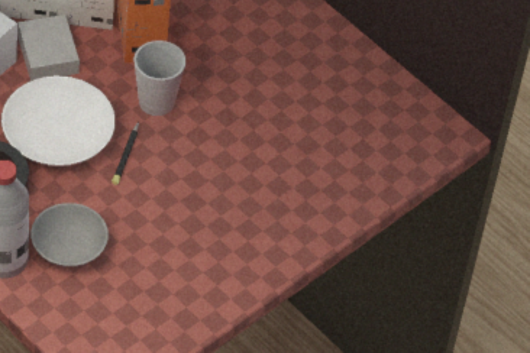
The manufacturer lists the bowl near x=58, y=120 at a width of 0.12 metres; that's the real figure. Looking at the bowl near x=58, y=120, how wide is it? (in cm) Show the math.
Real size ~ 12.0 cm (given)
No estimate is needed, so the answer is 12.0 cm.
